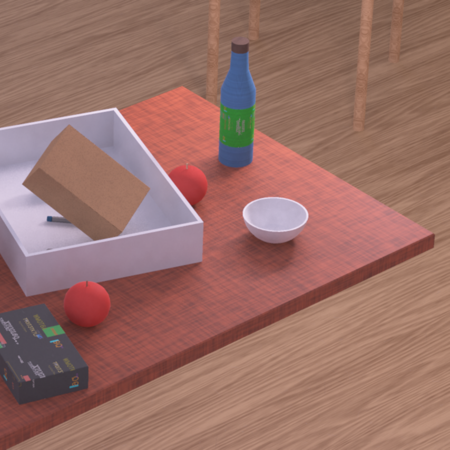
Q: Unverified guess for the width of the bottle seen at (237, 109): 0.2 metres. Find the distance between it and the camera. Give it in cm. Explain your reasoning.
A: Physical size ≈ 5.9 cm
Endpoints: (220, 101), (255, 102)
Size in pixels = √((255 − 220)² + (102 − 101)²) = 35 px
Focal length ≈ 2250 px
Depth = focal length × physical size / size in pixels = 2250 × 5.9 / 35 = 379.3 cm
